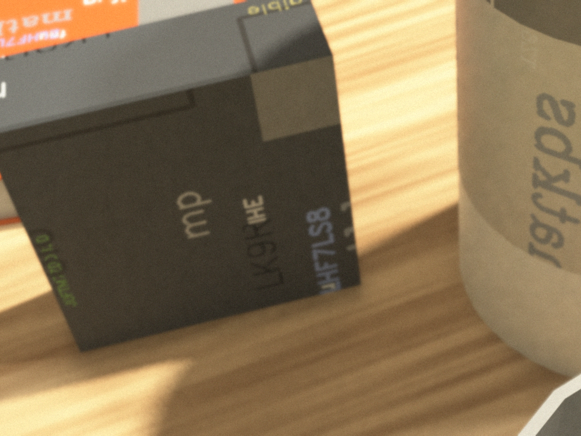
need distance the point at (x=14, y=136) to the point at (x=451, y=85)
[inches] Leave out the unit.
6.6
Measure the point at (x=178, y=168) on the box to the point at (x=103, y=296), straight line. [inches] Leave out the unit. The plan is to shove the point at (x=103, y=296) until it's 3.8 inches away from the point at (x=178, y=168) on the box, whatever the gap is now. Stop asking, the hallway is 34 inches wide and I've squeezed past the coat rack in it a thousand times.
1.9
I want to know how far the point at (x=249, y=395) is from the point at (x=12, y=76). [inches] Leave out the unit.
4
